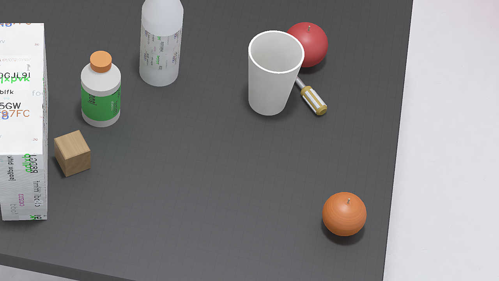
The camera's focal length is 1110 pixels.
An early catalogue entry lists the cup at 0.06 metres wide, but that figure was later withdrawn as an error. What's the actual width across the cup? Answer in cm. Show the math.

Distance ≈ 161.4 cm
Opposite edges: (248, 72), (298, 72)
Size in pixels = 298 - 248 = 50 px
True size = distance × size in pixels / focal length = 161.4 × 50 / 1110 = 7.3 cm
